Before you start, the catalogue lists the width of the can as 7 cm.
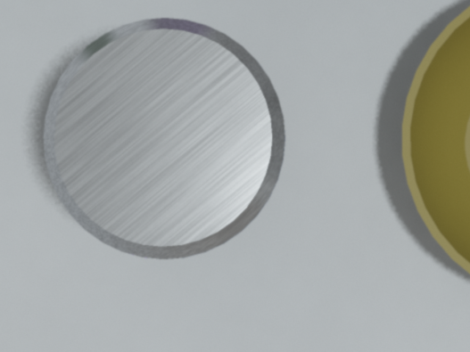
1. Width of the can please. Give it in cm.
7 cm
